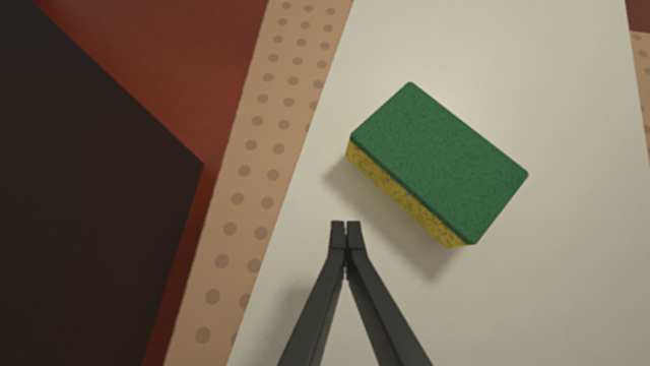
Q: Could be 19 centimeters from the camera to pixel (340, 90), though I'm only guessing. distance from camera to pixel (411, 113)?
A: 18.1 centimeters.
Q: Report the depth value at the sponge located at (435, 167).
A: 16.8 centimeters.
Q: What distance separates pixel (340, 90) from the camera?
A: 22.7 centimeters.
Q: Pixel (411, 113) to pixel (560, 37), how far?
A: 22.1 centimeters.
